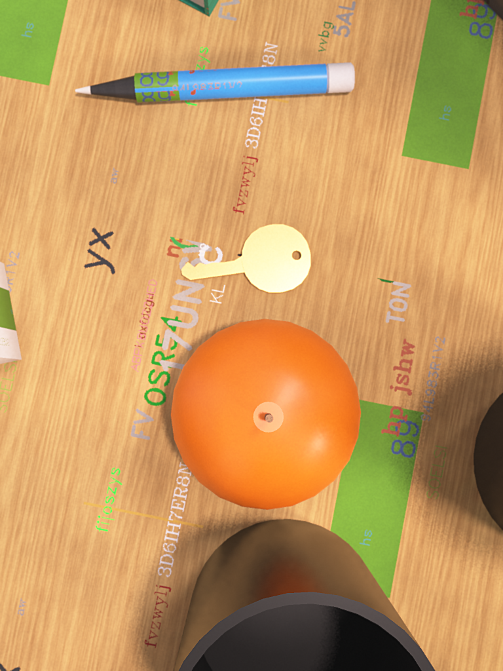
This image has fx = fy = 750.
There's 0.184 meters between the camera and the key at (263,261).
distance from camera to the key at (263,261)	0.184 meters.
